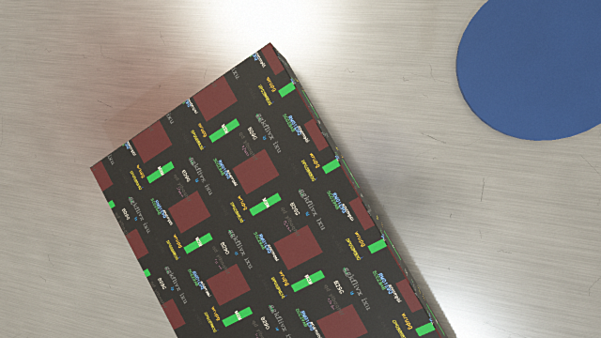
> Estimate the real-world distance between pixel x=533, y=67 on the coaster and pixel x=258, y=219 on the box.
8 inches.
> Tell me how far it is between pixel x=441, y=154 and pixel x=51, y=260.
13 inches.
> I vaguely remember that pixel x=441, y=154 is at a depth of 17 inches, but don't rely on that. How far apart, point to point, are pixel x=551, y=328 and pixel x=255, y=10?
12 inches.
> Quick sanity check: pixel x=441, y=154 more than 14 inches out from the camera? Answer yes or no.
No.
